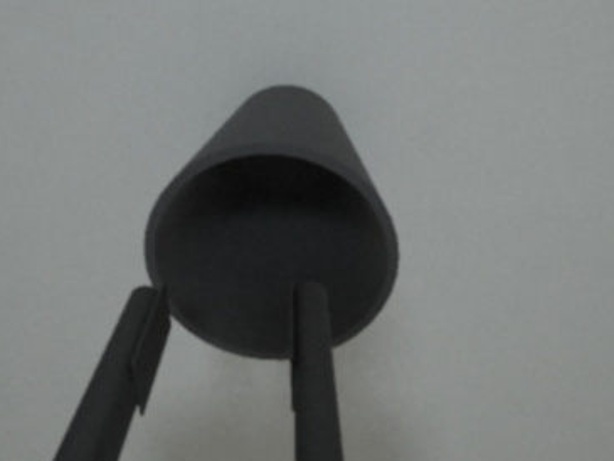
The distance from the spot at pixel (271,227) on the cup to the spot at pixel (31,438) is 0.224 m.
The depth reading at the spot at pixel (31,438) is 0.334 m.
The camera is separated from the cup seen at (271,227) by 0.224 m.
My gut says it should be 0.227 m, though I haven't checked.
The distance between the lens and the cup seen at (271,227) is 0.224 m.
